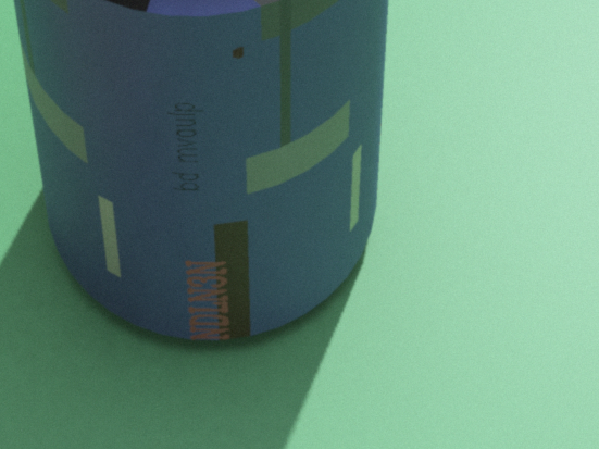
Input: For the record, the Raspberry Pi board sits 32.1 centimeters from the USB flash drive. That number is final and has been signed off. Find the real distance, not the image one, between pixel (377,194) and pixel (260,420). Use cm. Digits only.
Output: 5.2
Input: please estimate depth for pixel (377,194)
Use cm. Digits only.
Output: 54.3
